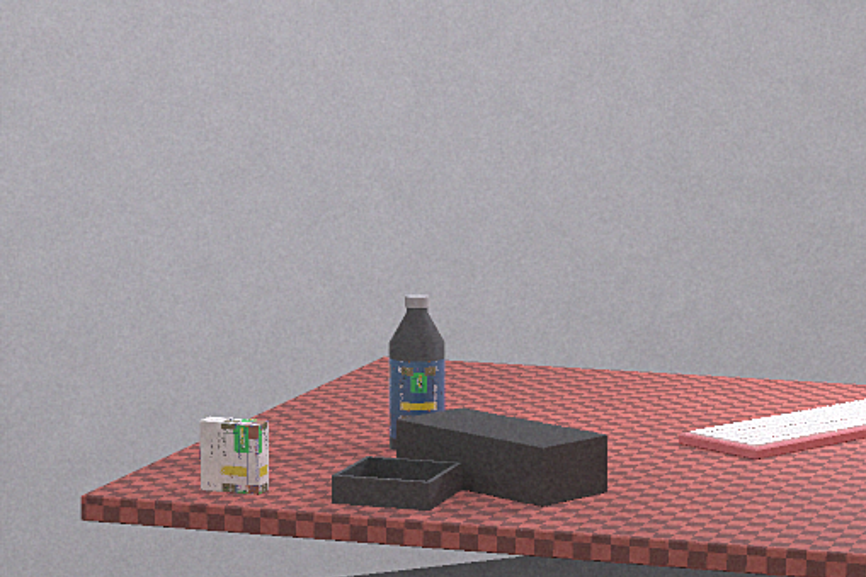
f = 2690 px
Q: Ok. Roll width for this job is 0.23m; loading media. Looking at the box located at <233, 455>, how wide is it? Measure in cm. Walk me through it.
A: Distance from the camera ≈ 305.6 cm
Endpoints: (201, 456), (267, 456)
Size in the image = 267 − 201 = 66 px
Real size = distance from the camera × size in the image / focal length = 305.6 × 66 / 2690 = 7.5 cm
